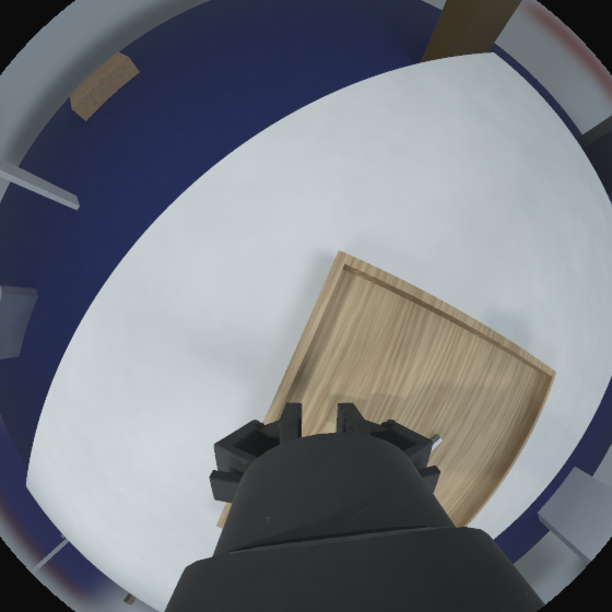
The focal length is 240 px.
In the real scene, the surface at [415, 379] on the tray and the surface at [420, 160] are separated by 7.9 inches, point to point.
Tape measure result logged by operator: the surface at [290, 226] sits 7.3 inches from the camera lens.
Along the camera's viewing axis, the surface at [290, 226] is 7.3 inches out.
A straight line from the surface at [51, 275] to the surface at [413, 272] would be 86.4 inches long.
